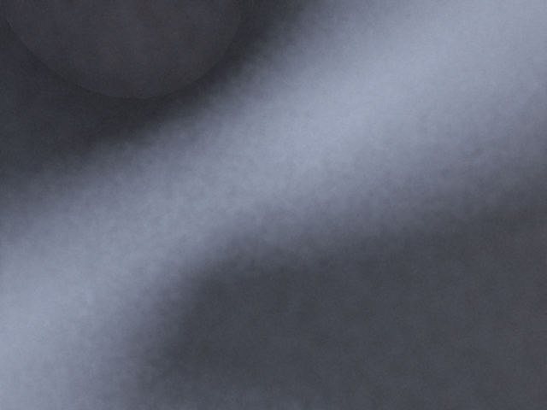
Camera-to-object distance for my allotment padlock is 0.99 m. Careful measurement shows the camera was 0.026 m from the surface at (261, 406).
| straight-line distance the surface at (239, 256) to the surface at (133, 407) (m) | 0.013 |
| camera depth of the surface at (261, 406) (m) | 0.026 |
